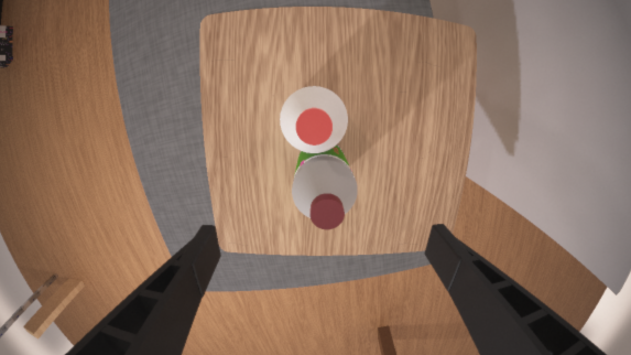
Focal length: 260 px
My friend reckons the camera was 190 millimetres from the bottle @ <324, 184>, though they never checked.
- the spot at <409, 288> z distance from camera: 1492 millimetres
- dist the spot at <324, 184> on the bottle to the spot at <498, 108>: 629 millimetres
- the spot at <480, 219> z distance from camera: 1335 millimetres
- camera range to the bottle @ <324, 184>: 238 millimetres
